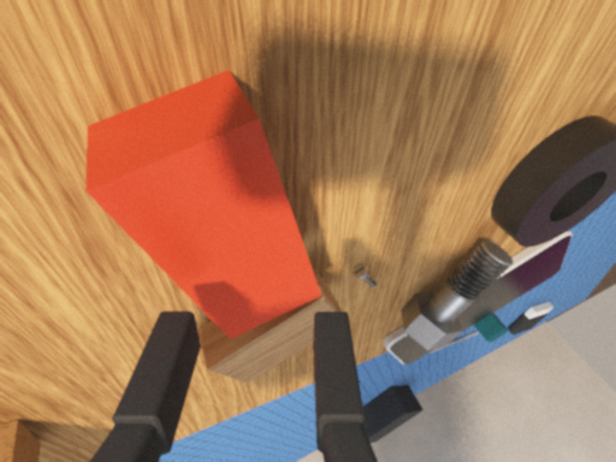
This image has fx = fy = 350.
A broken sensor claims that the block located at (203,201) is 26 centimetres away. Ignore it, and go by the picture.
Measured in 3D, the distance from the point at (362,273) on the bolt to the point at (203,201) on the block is 10.8 centimetres.
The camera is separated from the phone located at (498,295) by 27.5 centimetres.
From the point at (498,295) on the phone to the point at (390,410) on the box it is 17.6 centimetres.
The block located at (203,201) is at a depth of 8 centimetres.
